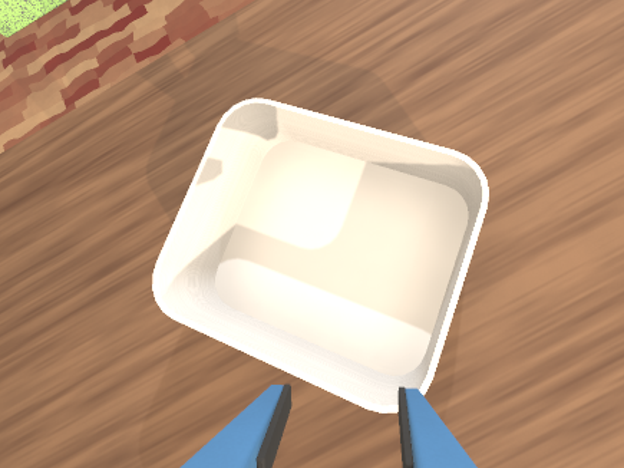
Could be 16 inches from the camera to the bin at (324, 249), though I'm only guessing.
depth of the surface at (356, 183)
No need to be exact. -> Around 10 inches.
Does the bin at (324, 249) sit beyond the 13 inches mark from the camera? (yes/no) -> No.
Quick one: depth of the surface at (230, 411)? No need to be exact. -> Around 10 inches.
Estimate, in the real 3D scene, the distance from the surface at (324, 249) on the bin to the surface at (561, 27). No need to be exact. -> Around 9 inches.
